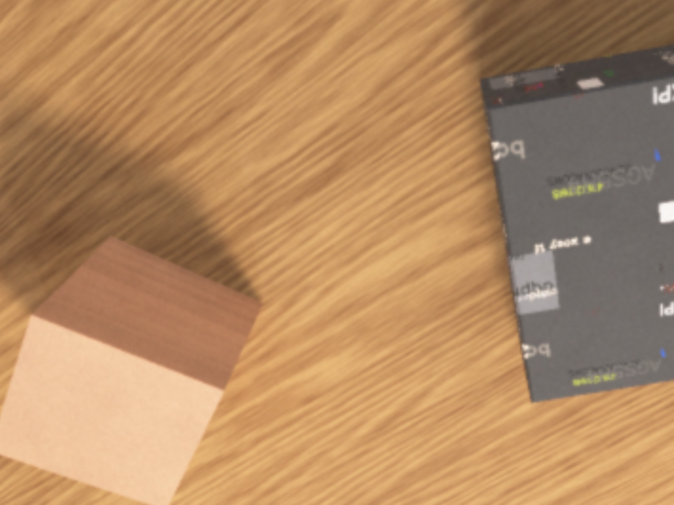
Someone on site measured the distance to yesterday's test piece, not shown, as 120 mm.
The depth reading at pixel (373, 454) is 245 mm.
